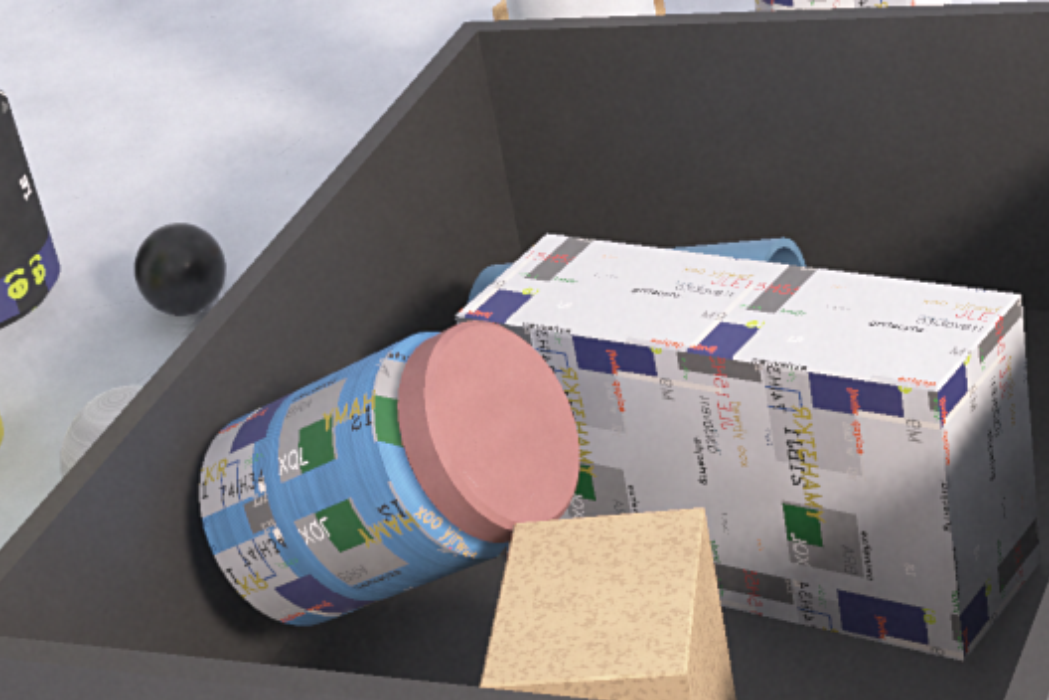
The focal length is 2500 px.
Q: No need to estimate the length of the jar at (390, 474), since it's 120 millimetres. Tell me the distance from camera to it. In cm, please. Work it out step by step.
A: Real size ~ 12.0 cm (your figure)
Edges: (217, 557), (565, 394)
Apparent size = sqrt((565 - 217)**2 + (557 - 394)**2) = 384 px
Depth = focal length * real size / apparent size = 2500 * 12.0 / 384 = 78.1 cm
